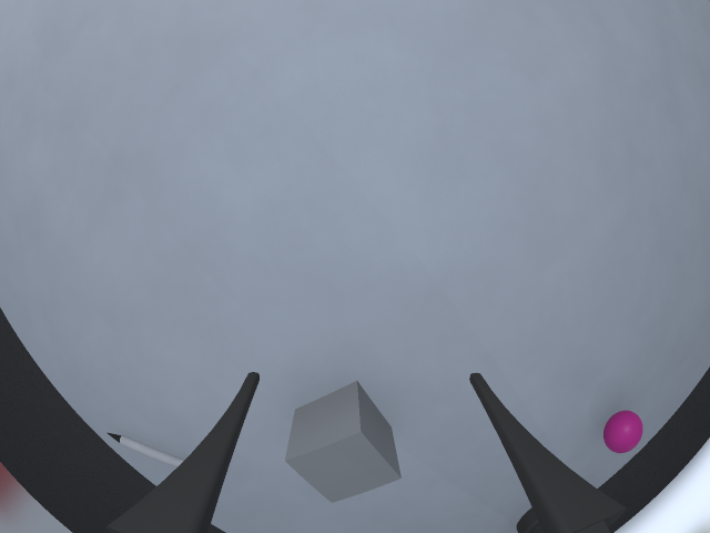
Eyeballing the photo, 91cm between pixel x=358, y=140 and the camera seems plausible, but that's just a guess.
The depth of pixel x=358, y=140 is 15cm.
